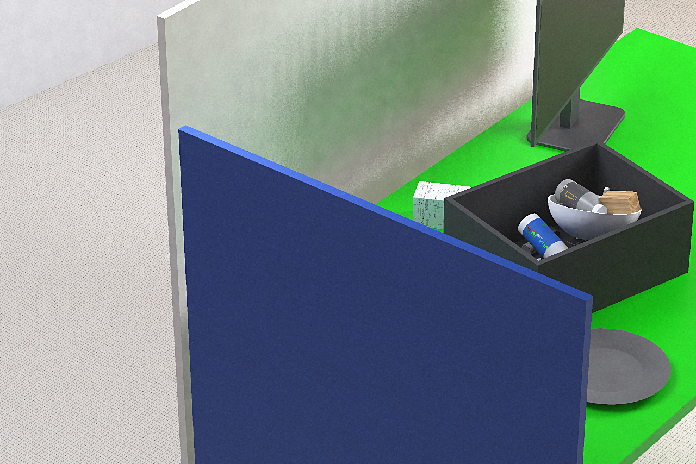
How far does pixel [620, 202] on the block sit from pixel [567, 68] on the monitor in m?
0.5 m
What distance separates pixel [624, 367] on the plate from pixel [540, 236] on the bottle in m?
0.34 m
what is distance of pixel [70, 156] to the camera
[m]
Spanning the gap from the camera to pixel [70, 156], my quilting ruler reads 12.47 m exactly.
12.47 m
